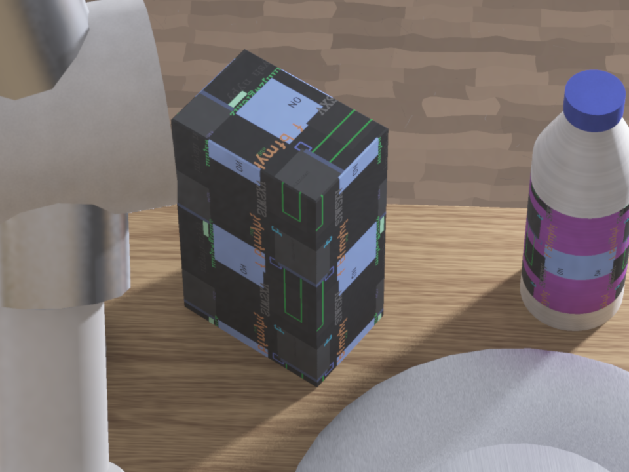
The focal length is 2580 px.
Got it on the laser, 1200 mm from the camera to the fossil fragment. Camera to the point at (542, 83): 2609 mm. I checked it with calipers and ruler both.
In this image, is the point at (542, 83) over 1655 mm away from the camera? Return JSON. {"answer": true}
